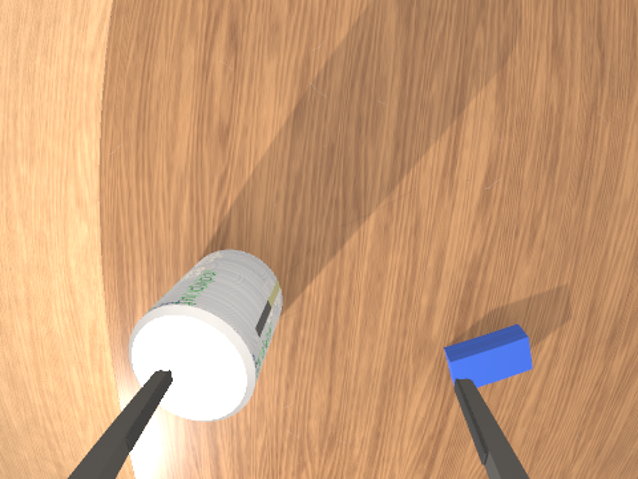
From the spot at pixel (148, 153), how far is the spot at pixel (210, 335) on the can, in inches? ~6.3 inches
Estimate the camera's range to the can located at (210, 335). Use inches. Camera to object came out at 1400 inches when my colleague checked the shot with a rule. About 8.4 inches, going by the photo. Is 1400 inches a typo?
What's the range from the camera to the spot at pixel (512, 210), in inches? ~11.6 inches
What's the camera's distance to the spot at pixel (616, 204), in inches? ~11.3 inches
